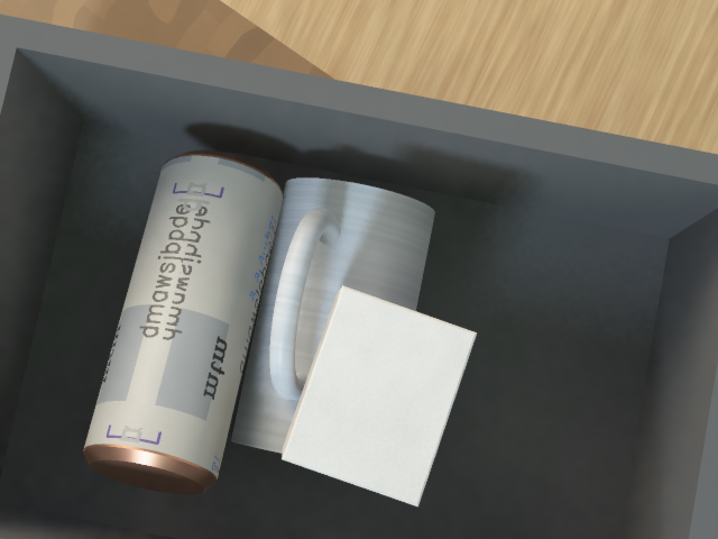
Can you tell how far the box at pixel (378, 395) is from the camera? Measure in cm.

44.6

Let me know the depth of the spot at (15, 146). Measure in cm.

50.1

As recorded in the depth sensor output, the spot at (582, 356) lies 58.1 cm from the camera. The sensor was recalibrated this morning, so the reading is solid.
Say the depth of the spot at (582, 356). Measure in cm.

58.1

